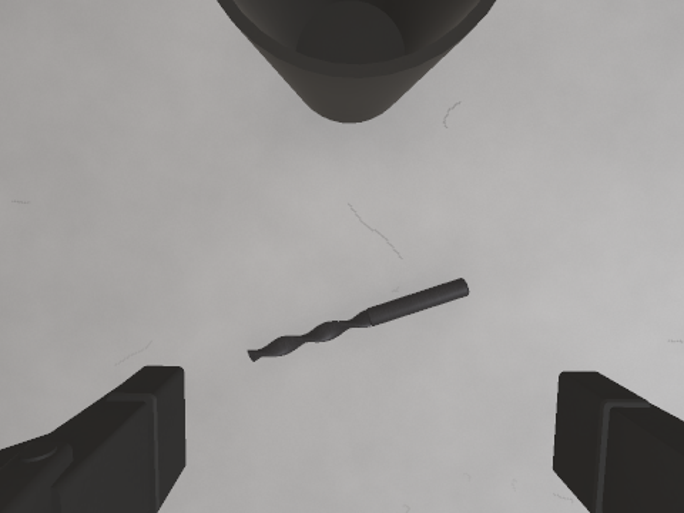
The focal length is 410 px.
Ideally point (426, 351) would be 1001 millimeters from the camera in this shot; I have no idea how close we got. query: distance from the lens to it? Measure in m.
about 0.185 metres

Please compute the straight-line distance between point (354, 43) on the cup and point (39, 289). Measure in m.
about 0.177 metres

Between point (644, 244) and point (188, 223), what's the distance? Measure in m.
about 0.201 metres

